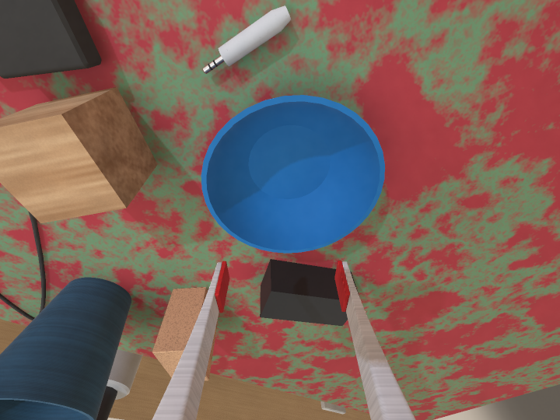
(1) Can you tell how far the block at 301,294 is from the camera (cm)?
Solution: roughly 22.8 centimetres
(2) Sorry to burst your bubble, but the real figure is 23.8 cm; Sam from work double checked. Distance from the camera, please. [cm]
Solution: 23.8 centimetres
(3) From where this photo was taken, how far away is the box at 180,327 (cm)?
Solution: roughly 24.8 centimetres
